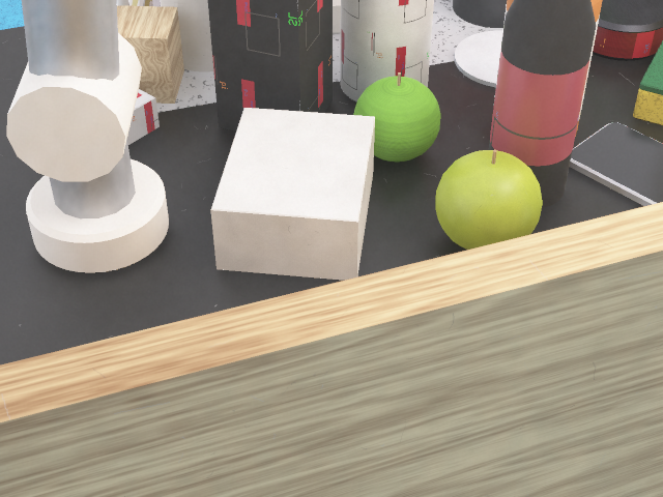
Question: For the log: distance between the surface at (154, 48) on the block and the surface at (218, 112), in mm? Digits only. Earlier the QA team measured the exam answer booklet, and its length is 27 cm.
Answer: 72

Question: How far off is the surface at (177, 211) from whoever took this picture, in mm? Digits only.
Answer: 763

